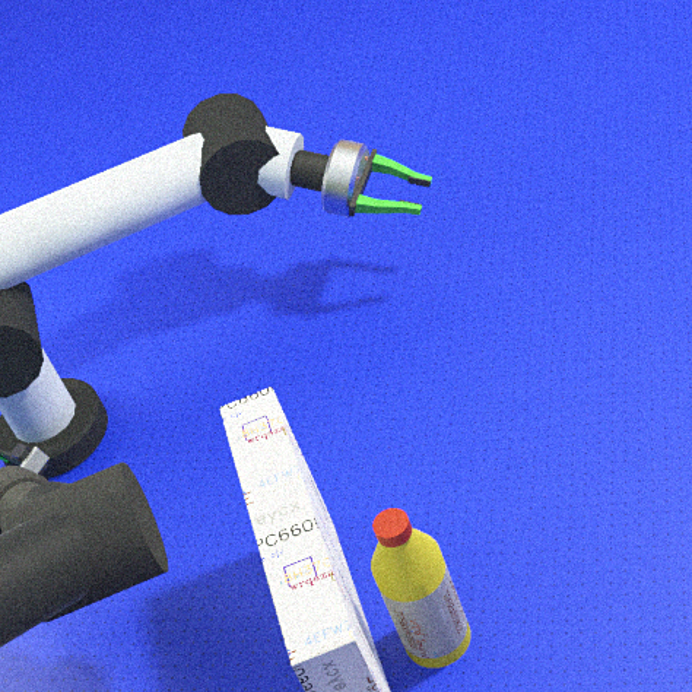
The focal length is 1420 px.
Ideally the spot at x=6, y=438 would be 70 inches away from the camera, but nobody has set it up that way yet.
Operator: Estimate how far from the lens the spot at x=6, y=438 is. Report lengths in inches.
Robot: 61.2
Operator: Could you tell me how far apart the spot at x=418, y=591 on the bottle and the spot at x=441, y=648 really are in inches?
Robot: 3.3
